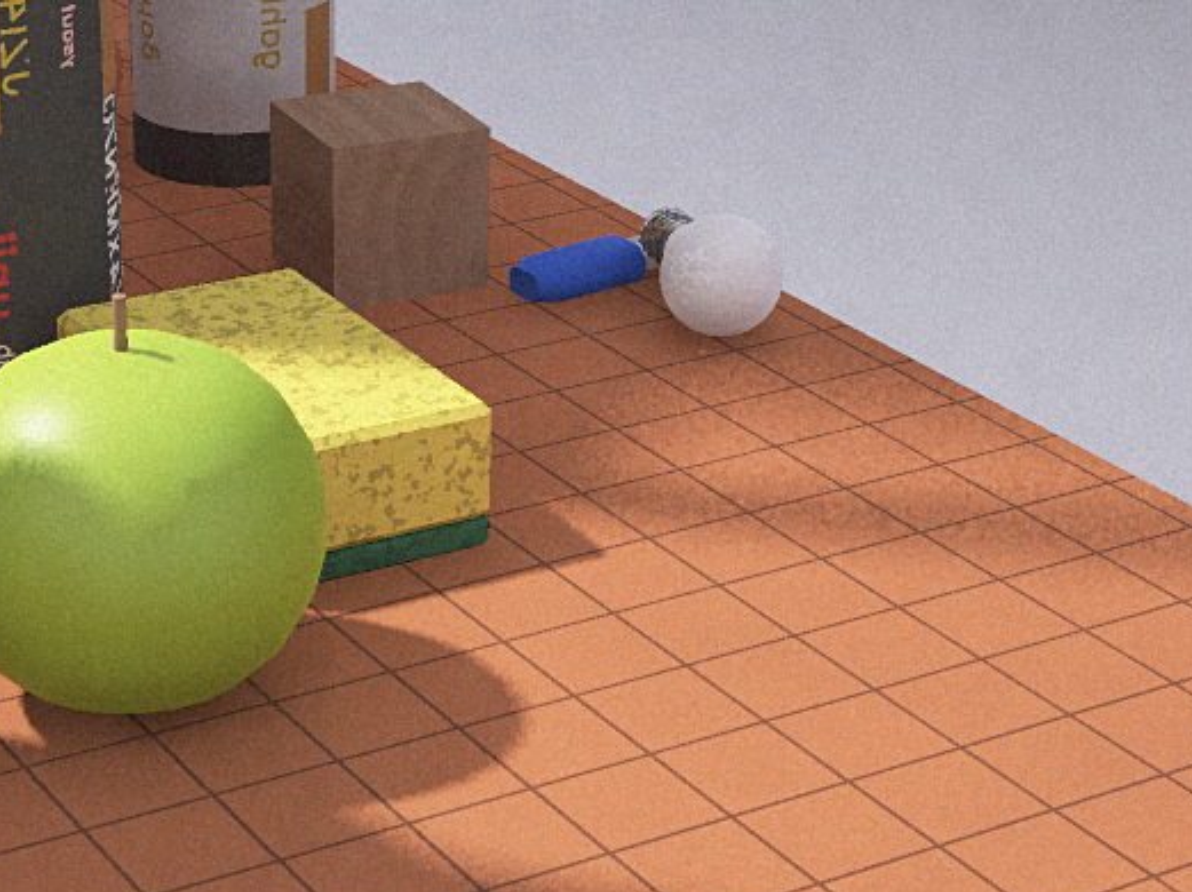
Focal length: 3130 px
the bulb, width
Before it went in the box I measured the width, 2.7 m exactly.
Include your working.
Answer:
2.7 m can't be right, so I'll go by the picture.
Depth ≈ 72.2 cm
Endpoints: (662, 271), (781, 271)
Size in pixels = 781 − 662 = 119 px
Physical size = depth × size in pixels ÷ focal length = 72.2 × 119 ÷ 3130 = 2.7 cm
